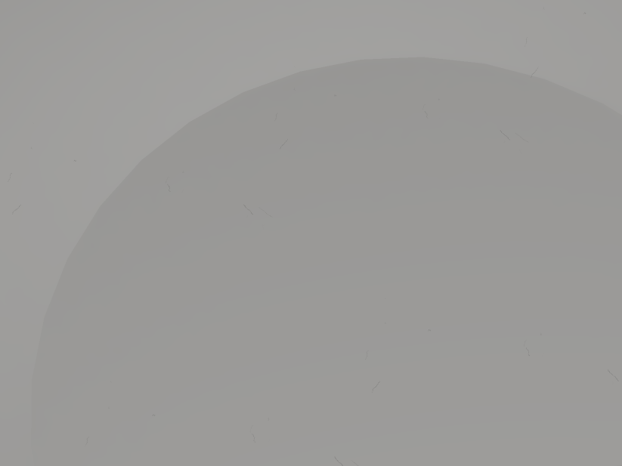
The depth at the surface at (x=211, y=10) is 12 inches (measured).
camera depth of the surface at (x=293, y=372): 11 inches
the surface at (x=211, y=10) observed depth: 12 inches
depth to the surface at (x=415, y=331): 11.1 inches
